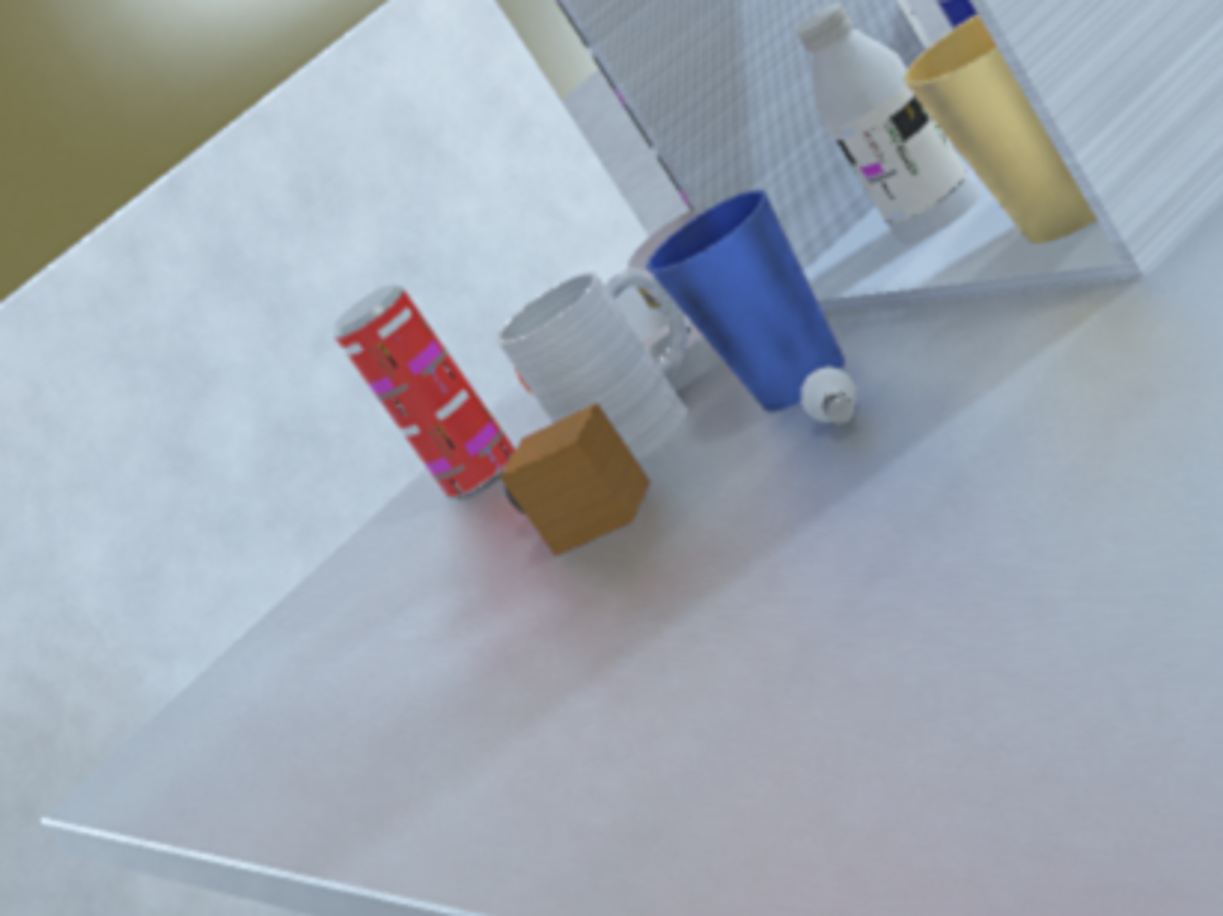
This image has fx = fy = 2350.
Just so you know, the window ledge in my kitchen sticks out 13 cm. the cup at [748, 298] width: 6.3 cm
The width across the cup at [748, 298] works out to 6.3 cm.
